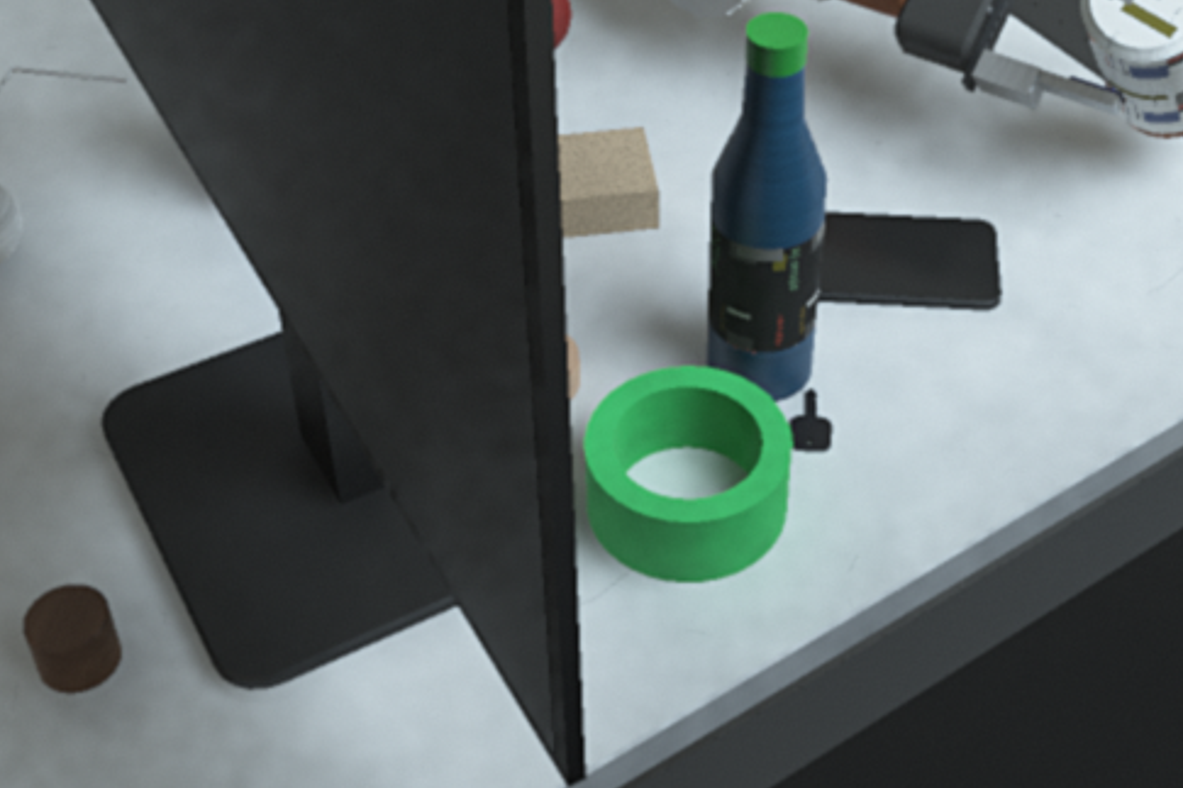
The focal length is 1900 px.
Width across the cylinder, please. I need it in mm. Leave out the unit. 38
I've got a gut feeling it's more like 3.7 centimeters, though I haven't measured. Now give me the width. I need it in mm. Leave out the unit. 38
